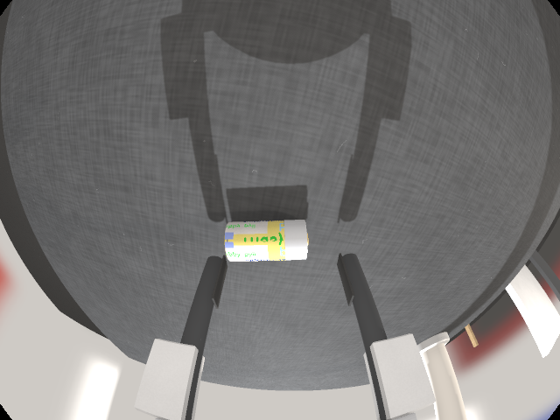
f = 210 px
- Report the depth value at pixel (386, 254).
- 6.4 inches
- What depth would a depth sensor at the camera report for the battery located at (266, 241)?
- 4.9 inches
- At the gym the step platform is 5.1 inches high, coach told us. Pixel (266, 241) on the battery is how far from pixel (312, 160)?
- 2.1 inches
